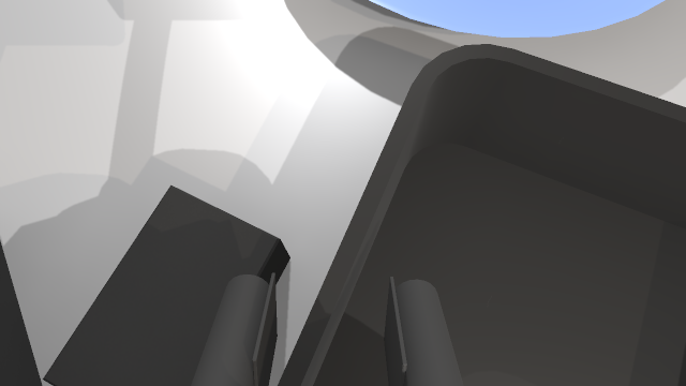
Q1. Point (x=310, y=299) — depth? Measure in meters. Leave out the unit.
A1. 0.177

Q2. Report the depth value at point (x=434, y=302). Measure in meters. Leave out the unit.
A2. 0.114

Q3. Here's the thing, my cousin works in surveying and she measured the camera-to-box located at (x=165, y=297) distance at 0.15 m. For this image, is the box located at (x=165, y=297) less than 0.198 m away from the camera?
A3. Yes.

